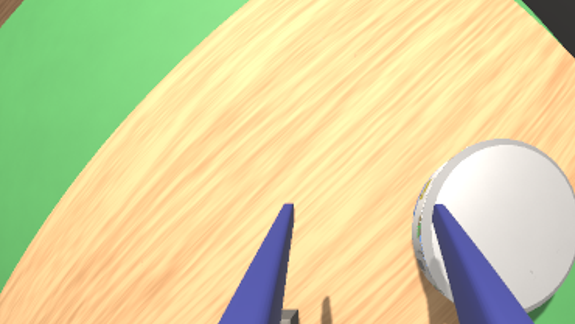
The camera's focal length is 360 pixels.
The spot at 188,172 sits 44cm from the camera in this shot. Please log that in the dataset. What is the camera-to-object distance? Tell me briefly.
The camera is 44cm from the spot at 188,172.
